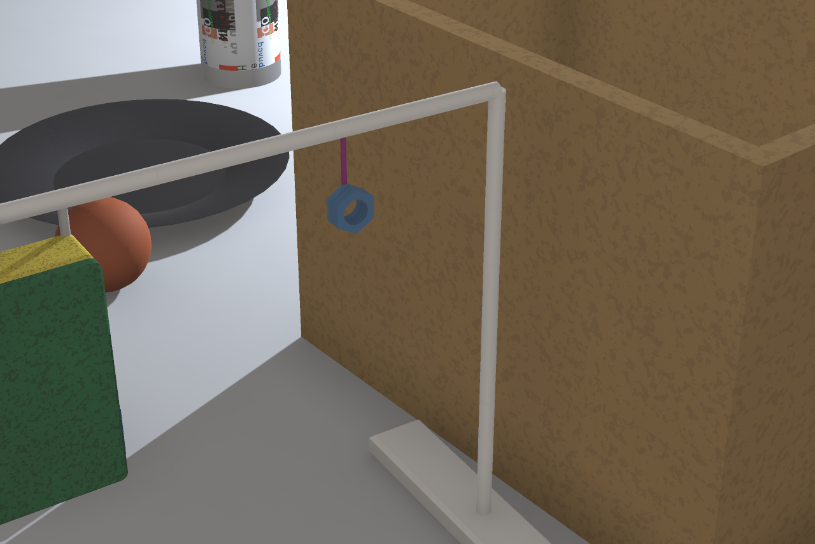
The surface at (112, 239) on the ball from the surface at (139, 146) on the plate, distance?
217 mm.
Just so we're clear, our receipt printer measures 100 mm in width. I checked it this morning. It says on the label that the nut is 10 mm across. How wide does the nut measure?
10 mm.
